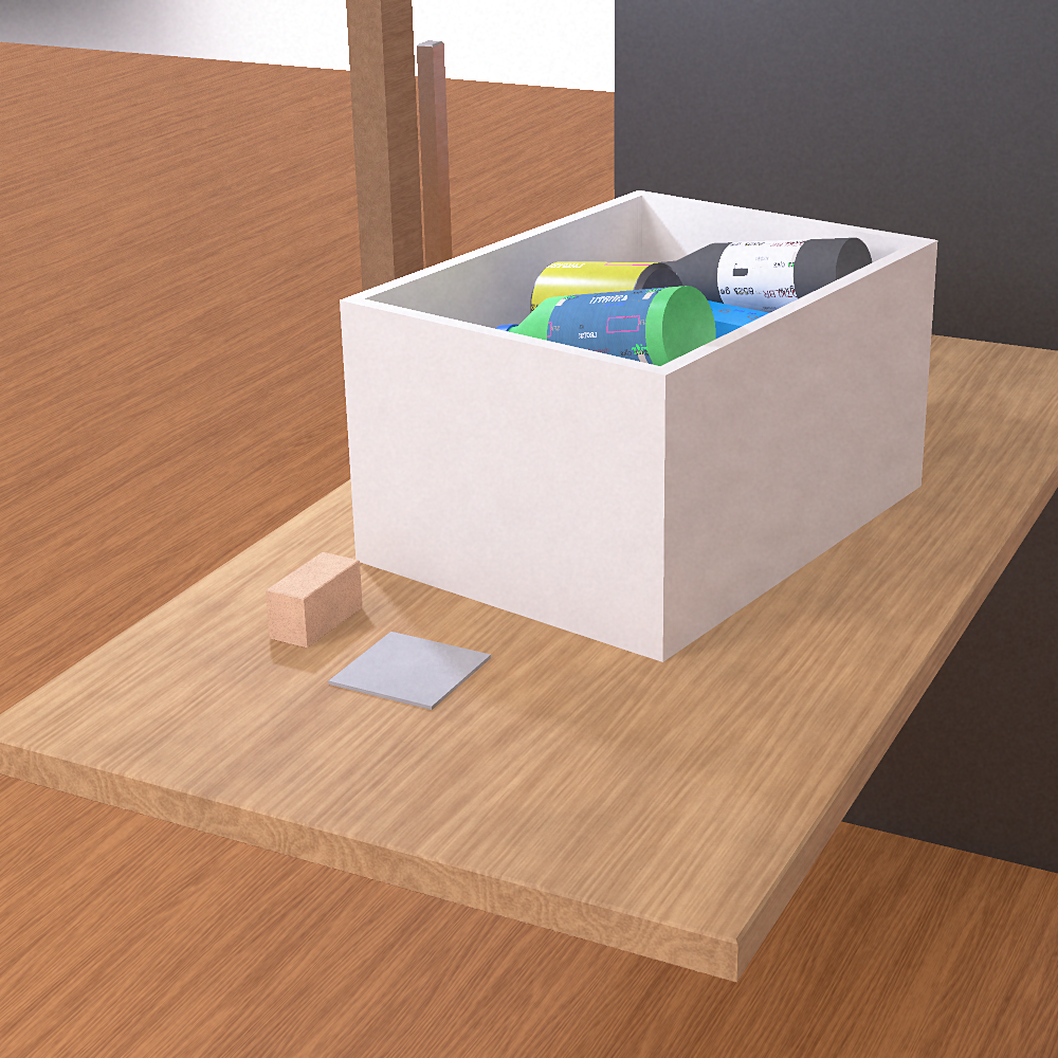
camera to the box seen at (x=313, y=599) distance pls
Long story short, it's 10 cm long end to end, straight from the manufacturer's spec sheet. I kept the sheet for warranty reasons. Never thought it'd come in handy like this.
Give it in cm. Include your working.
Actual size = 10.0 cm (given)
Edge pixels: (269, 630), (359, 569)
Size in pixels = sqrt((359 - 269)^2 + (630 - 569)^2) = 109 px
Focal length: about 1950 px
Depth = focal length * actual size / size in pixels = 1950 * 10.0 / 109 = 178.9 cm
